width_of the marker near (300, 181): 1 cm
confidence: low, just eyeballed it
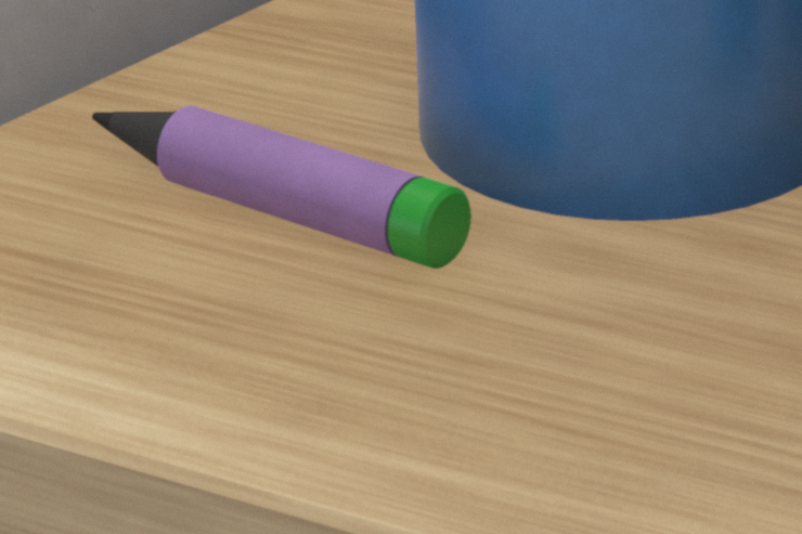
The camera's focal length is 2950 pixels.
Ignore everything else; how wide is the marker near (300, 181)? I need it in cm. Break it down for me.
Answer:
Distance from the camera ≈ 59.4 cm
Edge pixels: (267, 213), (292, 137)
Size in pixels = √((292 − 267)² + (213 − 137)²) = 80 px
Real size = distance from the camera × size in pixels ÷ focal length = 59.4 × 80 ÷ 2950 = 1.6 cm
